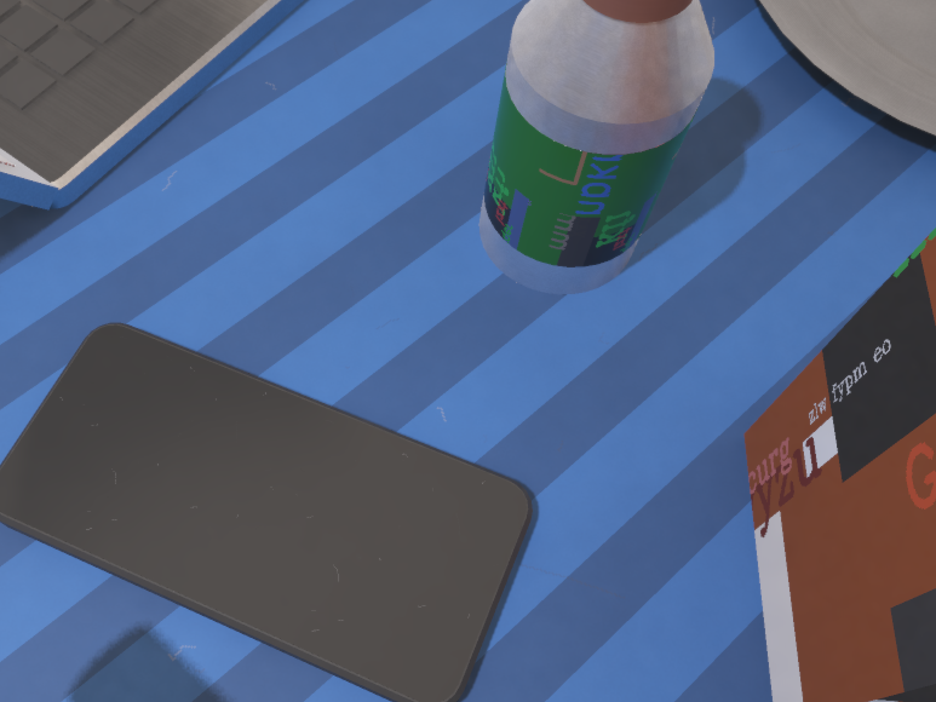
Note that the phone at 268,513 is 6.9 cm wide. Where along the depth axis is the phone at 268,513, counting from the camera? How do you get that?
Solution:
True size ~ 6.9 cm, as given
Edge pixels: (211, 618), (312, 398)
Apparent size = sqrt((312 - 211)**2 + (618 - 398)**2) = 242 px
Focal length ~ 880 px
Depth = focal length * true size / apparent size = 880 * 6.9 / 242 = 25.1 cm
